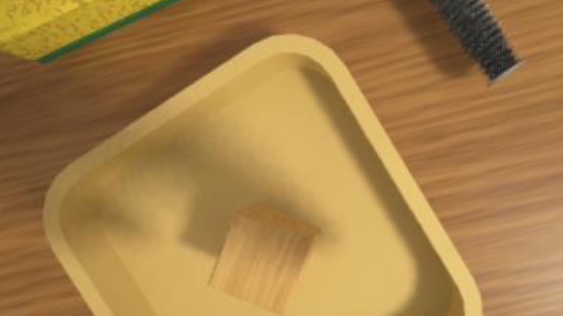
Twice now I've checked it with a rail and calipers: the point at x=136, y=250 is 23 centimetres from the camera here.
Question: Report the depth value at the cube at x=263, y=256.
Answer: 17.6 centimetres

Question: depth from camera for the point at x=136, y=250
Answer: 23 centimetres

